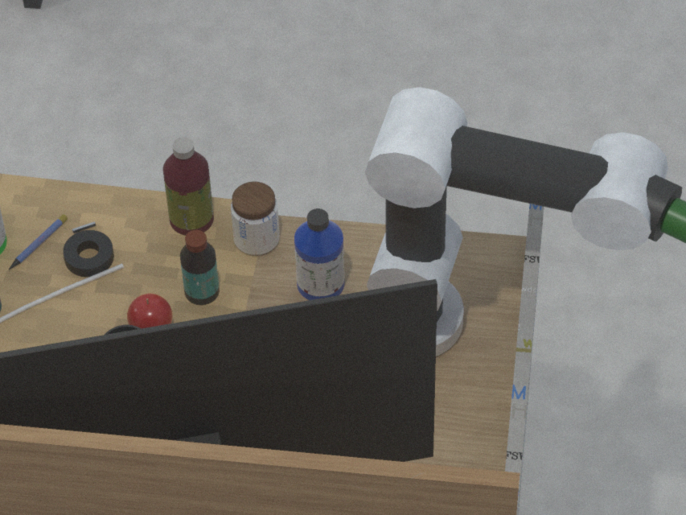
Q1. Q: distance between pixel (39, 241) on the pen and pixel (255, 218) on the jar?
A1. Around 1.1 ft.

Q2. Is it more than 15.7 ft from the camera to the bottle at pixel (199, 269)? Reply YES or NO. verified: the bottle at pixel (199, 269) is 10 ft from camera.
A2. NO

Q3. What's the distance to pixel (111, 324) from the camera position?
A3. Depth: 10.2 ft.

